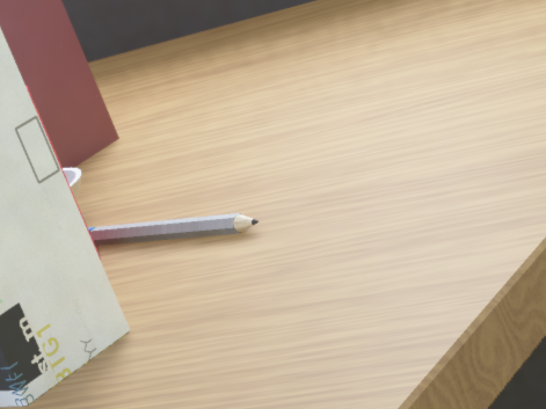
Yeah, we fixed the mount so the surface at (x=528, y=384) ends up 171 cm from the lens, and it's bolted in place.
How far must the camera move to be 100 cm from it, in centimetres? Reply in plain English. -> It works out to 71 cm.
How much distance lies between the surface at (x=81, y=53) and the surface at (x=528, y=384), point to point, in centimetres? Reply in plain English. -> It comes to 51 cm.
